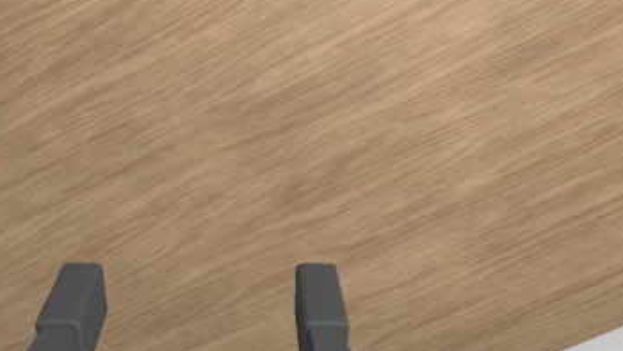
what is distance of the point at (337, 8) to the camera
About 311 millimeters.
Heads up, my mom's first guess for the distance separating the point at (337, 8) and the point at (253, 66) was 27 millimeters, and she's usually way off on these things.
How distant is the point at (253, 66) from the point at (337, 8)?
About 57 millimeters.
